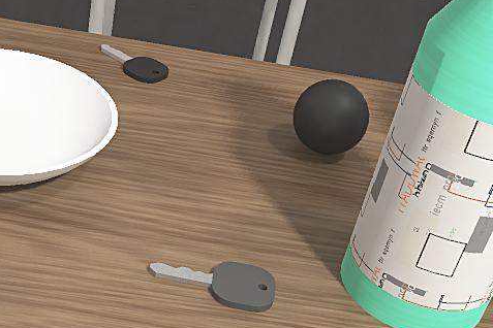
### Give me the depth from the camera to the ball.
About 44.7 cm from the camera.

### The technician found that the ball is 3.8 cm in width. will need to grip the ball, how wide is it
3.8 cm

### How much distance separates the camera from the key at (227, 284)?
37 cm from the camera.

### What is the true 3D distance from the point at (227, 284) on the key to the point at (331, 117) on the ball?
Straight line: 12.6 cm.

